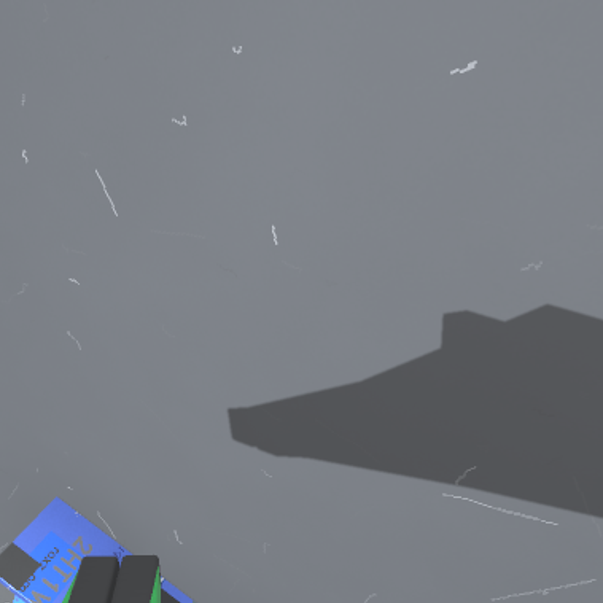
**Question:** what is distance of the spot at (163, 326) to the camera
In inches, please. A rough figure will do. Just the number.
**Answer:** 6

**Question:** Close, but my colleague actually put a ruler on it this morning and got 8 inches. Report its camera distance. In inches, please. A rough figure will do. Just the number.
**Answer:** 8

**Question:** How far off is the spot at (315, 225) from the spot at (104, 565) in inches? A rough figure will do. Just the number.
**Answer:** 4

